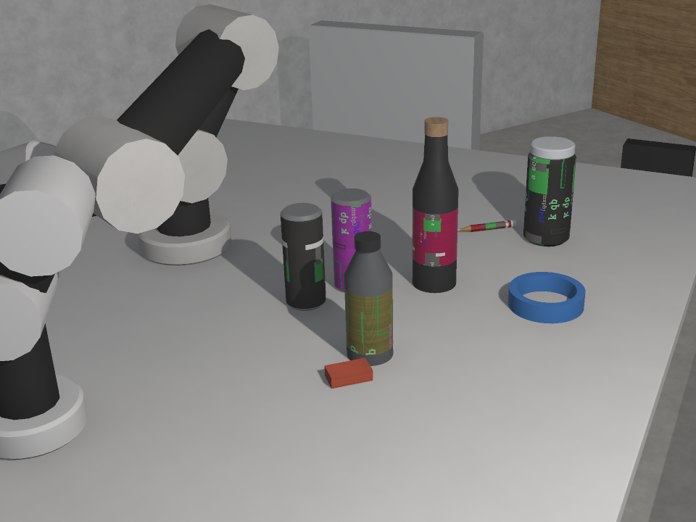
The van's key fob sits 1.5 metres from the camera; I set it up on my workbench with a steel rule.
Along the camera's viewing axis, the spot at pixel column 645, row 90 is 4.687 metres out.
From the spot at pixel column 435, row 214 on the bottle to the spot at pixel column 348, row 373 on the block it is 0.263 metres.
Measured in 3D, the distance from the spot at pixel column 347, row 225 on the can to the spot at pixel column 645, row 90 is 3.883 metres.
